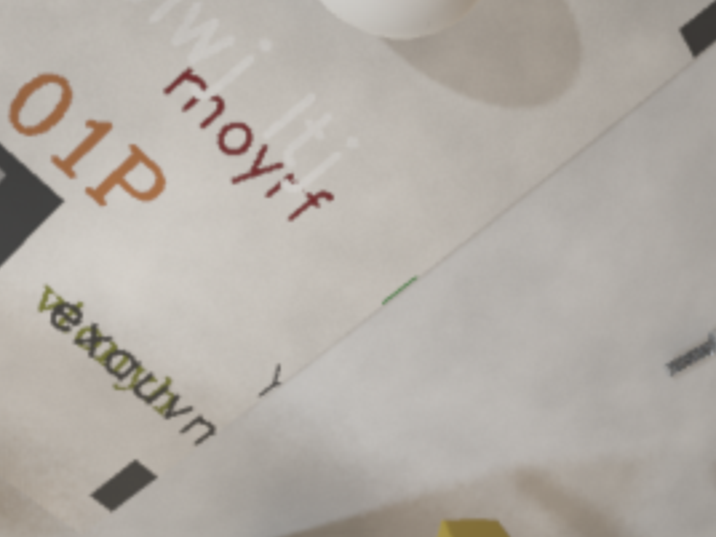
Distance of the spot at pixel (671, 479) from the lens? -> 28.6 centimetres
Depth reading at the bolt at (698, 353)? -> 25.3 centimetres
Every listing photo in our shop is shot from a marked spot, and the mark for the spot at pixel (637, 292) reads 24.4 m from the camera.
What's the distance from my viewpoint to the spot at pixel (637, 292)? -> About 24.4 centimetres, going by the photo. Is 24.4 m a typo?
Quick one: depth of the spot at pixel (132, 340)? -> 21.3 centimetres
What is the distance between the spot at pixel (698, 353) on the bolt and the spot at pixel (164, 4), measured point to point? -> 20.1 centimetres
